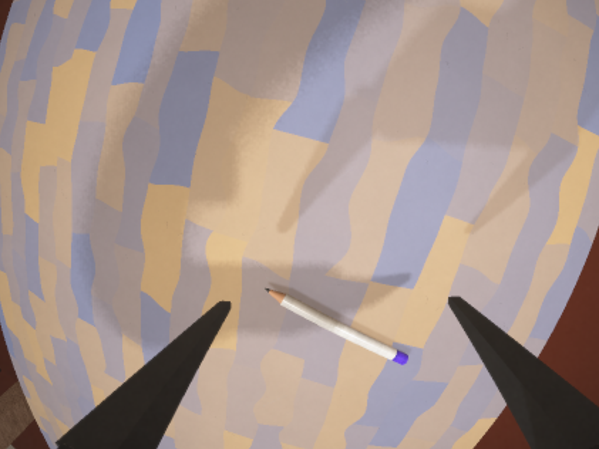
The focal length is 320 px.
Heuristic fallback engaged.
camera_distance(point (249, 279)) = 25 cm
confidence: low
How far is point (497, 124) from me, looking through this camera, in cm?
15
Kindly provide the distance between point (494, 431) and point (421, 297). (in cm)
165
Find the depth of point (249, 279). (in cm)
19
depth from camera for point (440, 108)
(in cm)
15
